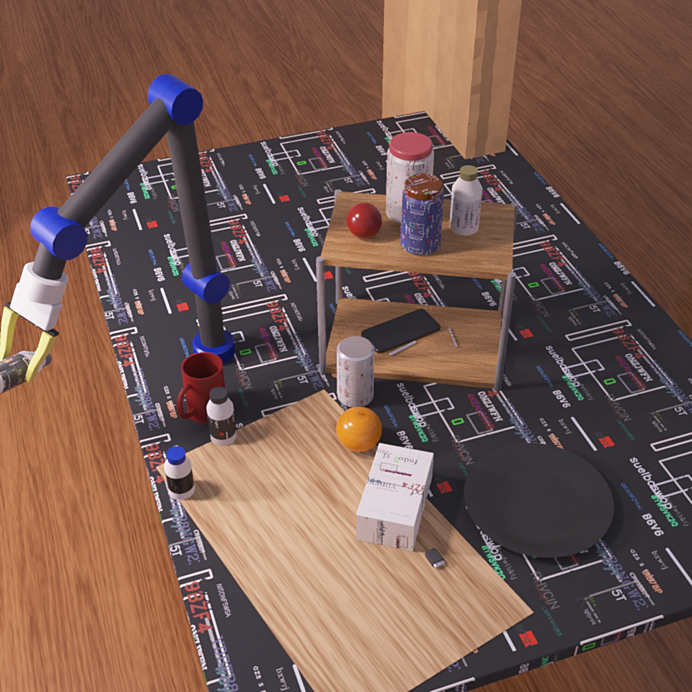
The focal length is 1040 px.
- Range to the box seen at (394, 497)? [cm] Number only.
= 165
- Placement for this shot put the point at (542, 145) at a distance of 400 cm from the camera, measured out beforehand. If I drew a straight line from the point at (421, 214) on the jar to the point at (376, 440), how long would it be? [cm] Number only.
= 41
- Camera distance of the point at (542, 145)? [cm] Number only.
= 400
